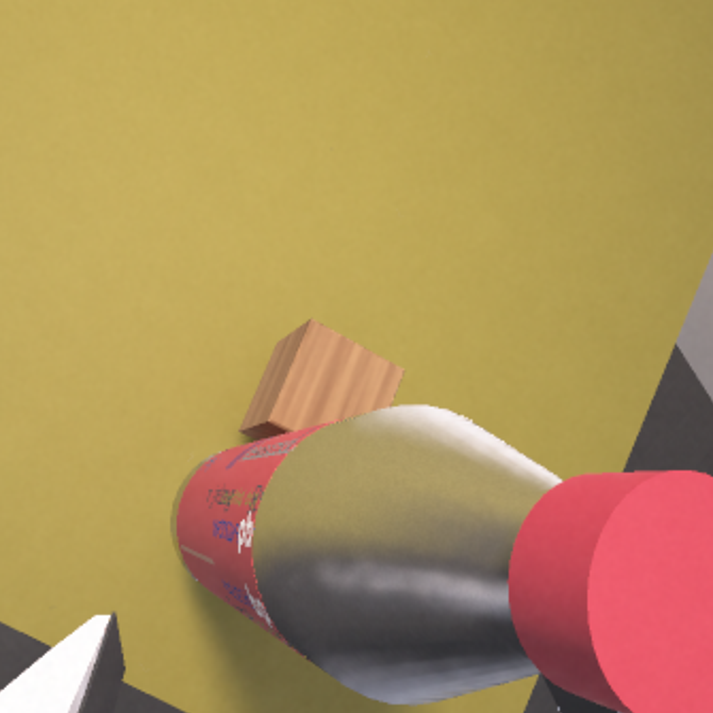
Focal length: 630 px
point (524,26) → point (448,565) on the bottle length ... 0.339 m.
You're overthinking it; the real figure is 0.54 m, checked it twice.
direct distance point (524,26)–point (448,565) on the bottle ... 0.54 m.
